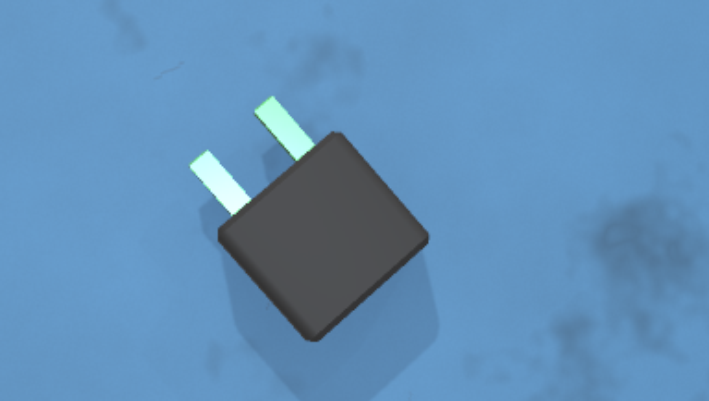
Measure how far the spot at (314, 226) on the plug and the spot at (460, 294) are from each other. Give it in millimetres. 48 mm
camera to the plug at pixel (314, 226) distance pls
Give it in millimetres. 250 mm
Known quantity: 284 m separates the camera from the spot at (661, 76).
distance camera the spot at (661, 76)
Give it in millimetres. Roughly 284 mm. The 284 m figure must have the wrong number or unit.
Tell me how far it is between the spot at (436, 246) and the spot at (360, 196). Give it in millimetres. 30 mm
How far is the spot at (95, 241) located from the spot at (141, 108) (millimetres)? 37 mm
